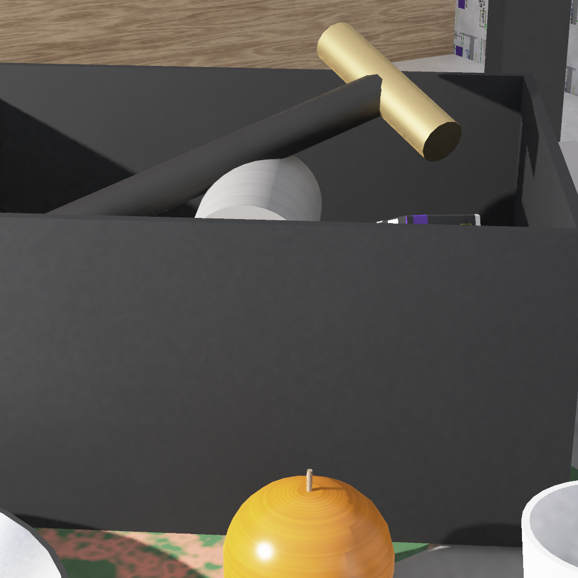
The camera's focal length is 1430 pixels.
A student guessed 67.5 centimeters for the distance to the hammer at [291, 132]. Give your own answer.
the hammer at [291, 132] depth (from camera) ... 80 centimeters.
